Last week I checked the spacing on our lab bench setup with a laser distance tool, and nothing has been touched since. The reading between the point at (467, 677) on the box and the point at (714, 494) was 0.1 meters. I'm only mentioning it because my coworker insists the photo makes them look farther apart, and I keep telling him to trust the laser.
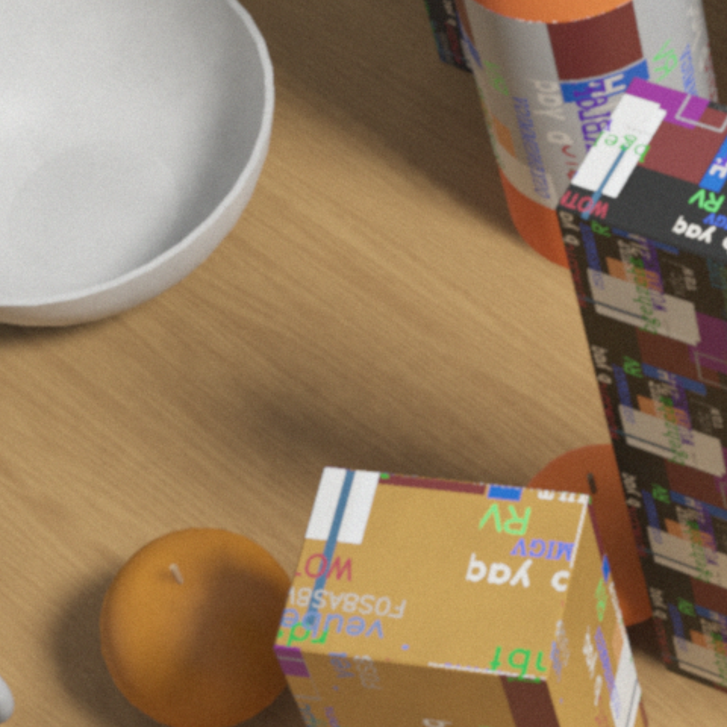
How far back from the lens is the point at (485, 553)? 1.057 meters
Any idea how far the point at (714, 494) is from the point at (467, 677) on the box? 0.1 meters
